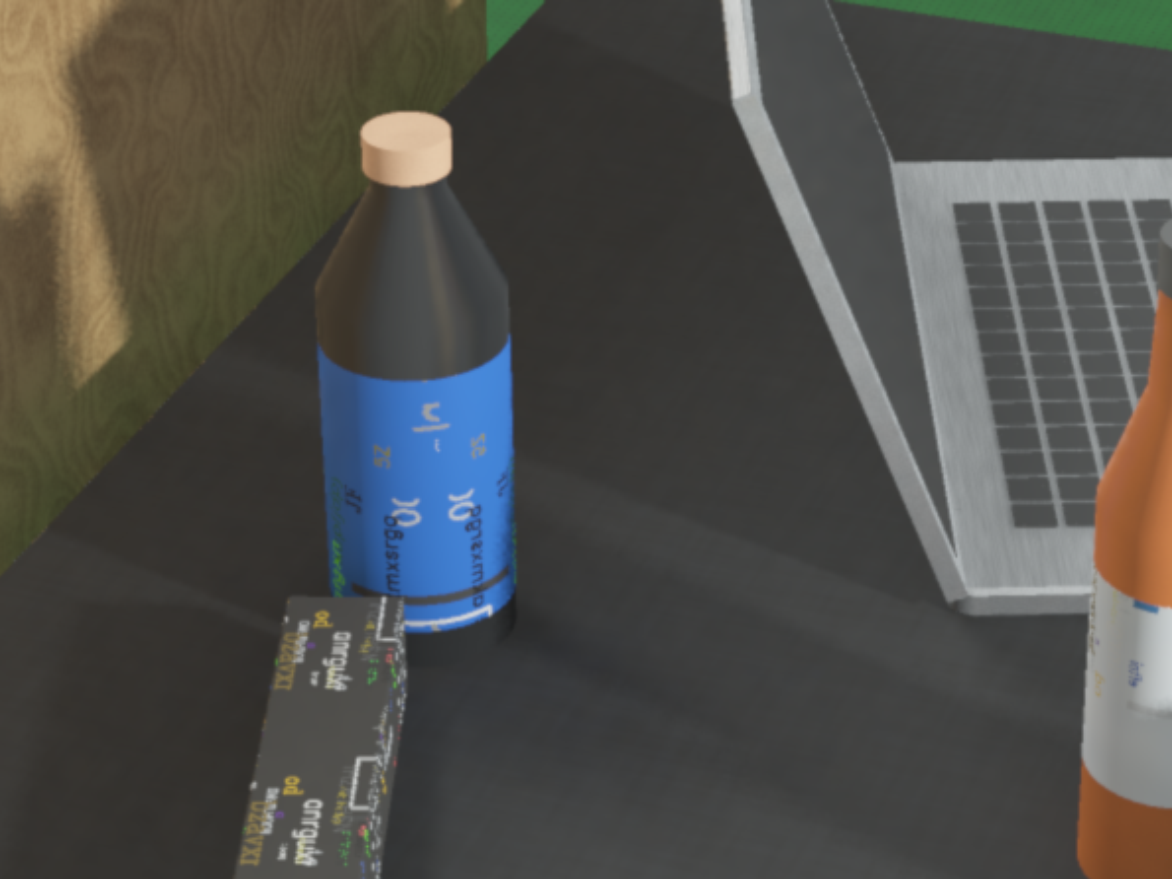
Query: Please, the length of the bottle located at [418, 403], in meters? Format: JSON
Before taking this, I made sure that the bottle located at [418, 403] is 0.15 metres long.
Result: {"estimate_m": 0.15}
